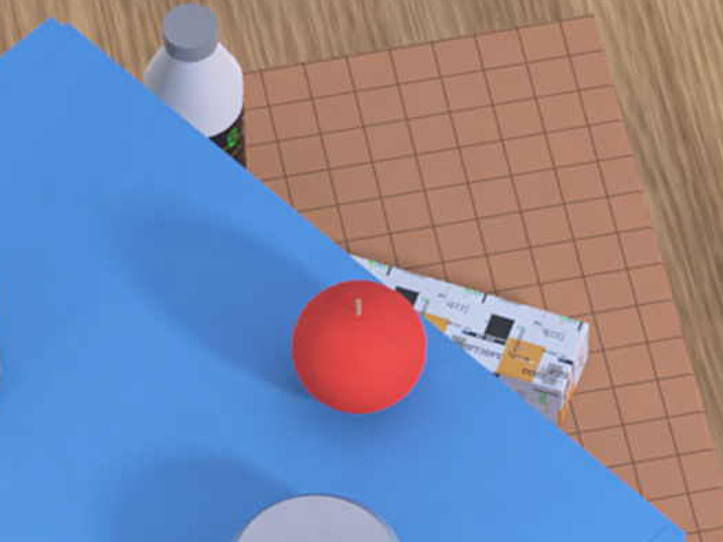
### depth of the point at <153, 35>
approximately 4.35 m

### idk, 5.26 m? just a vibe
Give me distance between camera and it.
approximately 4.35 m

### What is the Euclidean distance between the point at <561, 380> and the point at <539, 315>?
approximately 0.04 m

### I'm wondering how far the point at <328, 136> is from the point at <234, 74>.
approximately 0.14 m

